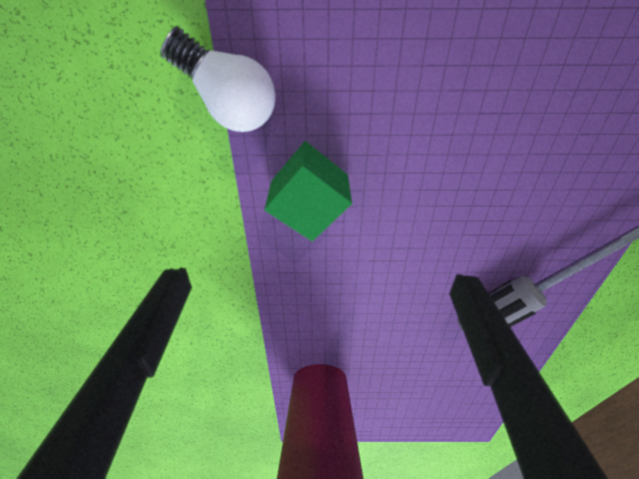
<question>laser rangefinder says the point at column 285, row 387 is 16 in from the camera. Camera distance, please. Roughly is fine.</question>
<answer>The depth is 16 in.</answer>
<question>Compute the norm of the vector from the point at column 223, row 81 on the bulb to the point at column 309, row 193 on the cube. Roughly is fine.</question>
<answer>It comes to 3 in.</answer>
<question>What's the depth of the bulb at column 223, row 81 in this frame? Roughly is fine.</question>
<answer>That's 6 in.</answer>
